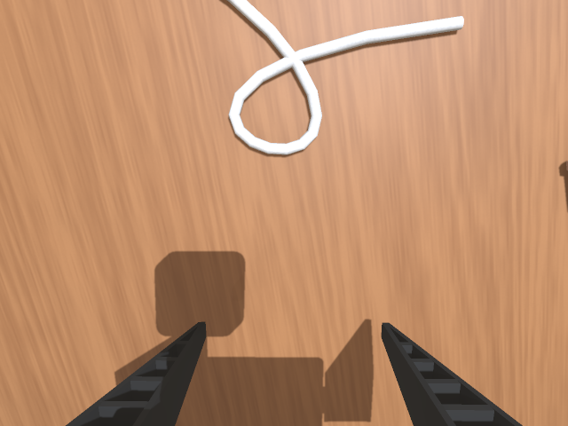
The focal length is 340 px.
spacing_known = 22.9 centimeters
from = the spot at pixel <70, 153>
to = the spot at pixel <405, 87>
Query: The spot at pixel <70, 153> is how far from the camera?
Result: That's 23.3 centimeters.
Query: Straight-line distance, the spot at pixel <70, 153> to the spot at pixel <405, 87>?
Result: You said it's 22.9 centimeters.
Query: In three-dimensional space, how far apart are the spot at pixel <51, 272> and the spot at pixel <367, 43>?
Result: I get 27.4 centimeters.
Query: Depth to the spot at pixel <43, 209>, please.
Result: 24.2 centimeters from the camera.
